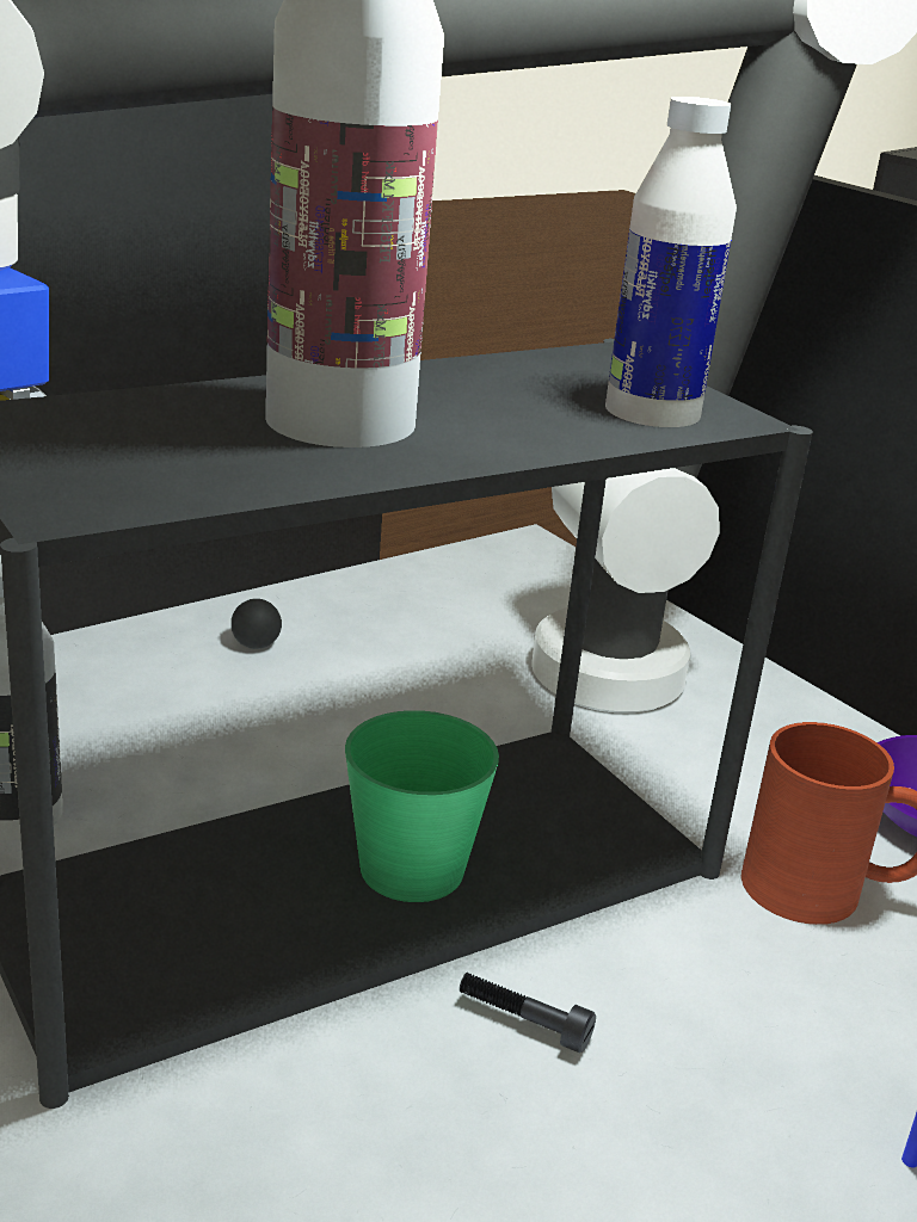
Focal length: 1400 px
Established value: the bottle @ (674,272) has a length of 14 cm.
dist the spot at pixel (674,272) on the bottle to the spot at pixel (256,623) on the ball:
42 cm
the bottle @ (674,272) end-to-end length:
14 cm
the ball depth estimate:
92 cm
